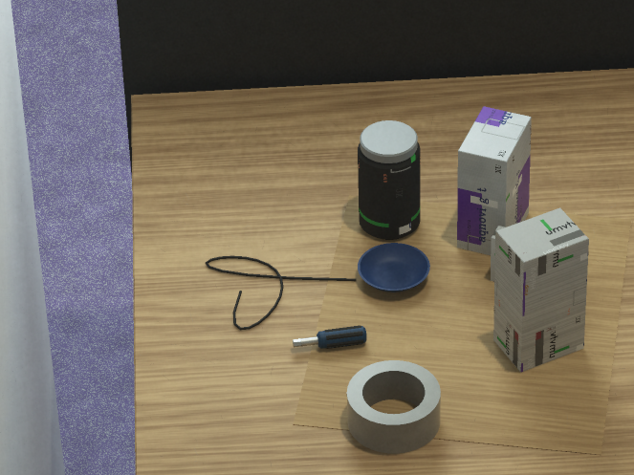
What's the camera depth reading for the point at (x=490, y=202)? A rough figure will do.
Its depth is about 3.7 m.
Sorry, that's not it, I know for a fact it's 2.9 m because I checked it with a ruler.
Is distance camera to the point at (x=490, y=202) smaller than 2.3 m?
No
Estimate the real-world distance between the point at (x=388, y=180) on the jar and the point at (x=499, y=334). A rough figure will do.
Straight line: 0.2 m.
